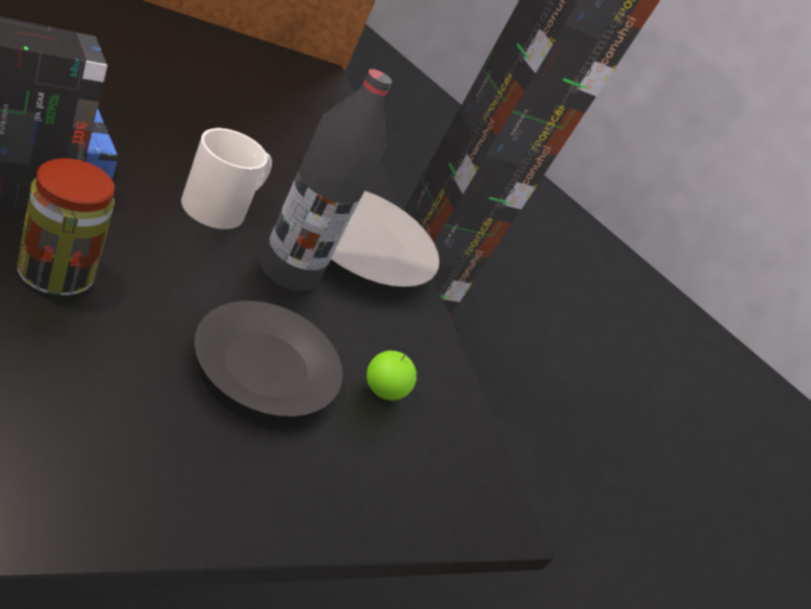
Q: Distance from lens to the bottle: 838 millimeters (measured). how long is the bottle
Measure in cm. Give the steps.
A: Distance from the camera ~ 83.8 cm (your figure)
Opposite edges: (278, 283), (383, 73)
Apparent size = sqrt((383 - 278)**2 + (283 - 73)**2) = 235 px
Focal length ~ 730 px
Real size = distance from the camera * apparent size / focal length = 83.8 * 235 / 730 = 27.0 cm
